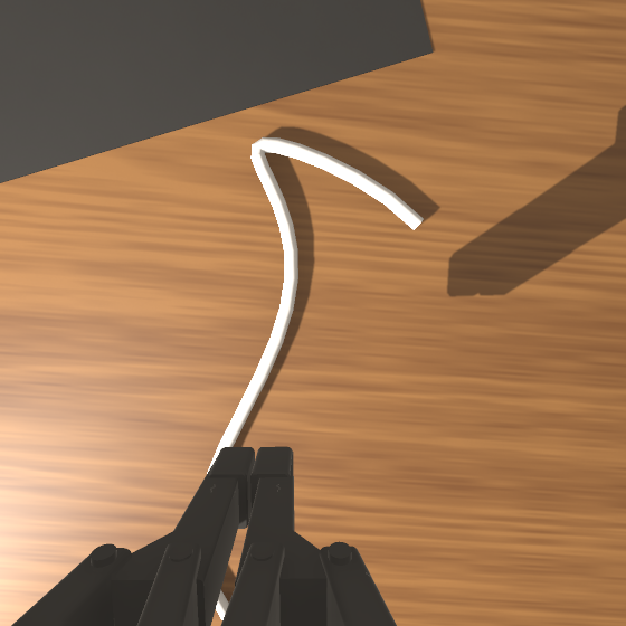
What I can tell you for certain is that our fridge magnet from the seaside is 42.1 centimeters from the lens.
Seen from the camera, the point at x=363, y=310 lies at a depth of 18 centimeters.
